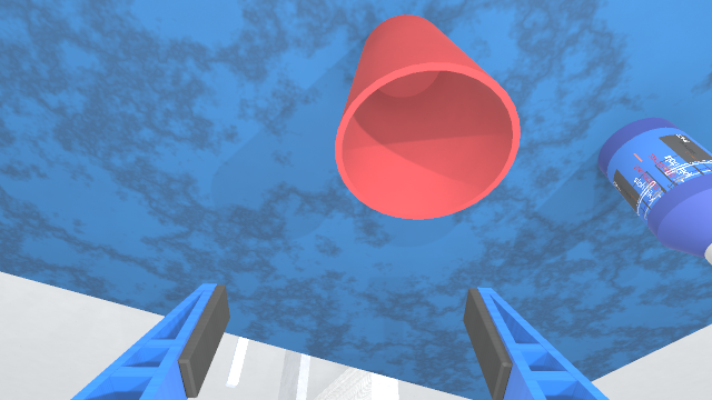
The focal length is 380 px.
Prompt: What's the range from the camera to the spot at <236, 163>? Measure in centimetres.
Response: Approx. 31 cm

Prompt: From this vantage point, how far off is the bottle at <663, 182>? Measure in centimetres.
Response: Approx. 24.1 cm

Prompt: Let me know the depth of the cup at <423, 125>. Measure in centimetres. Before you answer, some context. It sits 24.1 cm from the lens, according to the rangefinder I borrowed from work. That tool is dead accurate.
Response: 24.1 cm

